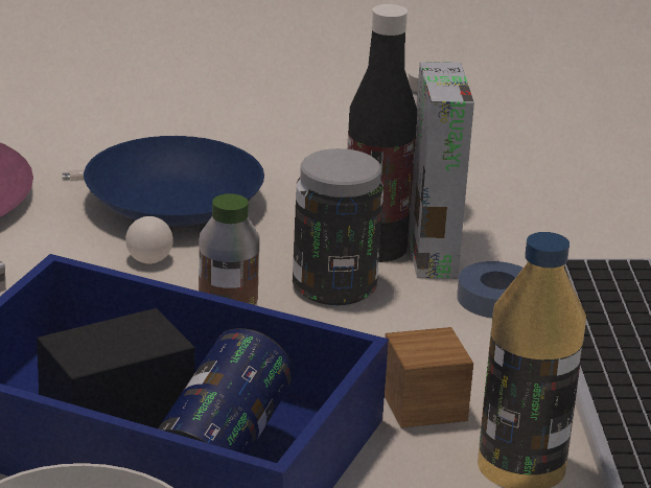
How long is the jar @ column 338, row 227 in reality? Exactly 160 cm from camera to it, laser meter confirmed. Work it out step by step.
Distance = 160.0 cm, as given
Opposite edges: (334, 304), (341, 149)
Apparent span = sqrt((341 - 334)**2 + (304 - 149)**2) = 155 px
Focal length ~ 1860 px
Physical span = distance * apparent span / focal length = 160.0 * 155 / 1860 = 13.3 cm
